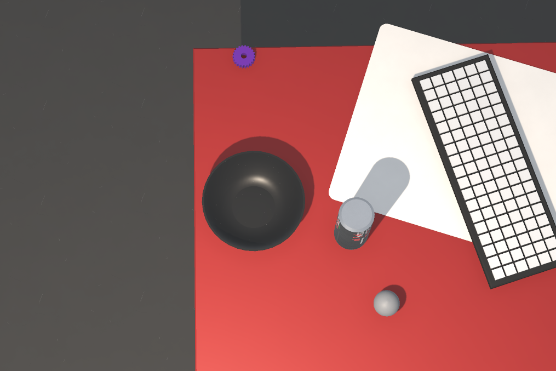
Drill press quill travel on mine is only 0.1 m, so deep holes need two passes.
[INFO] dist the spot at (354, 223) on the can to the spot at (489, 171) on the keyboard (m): 0.3
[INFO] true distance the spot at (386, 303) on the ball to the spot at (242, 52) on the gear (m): 0.5
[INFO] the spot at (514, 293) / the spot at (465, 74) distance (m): 0.4
